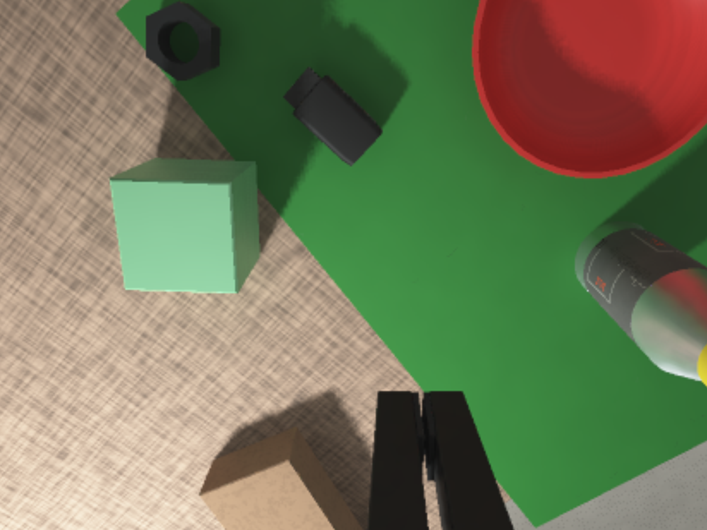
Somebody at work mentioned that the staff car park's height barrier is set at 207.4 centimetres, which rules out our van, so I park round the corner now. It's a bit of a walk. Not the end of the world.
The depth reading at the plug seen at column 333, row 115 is 27.7 centimetres.
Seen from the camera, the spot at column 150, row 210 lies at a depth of 25.8 centimetres.
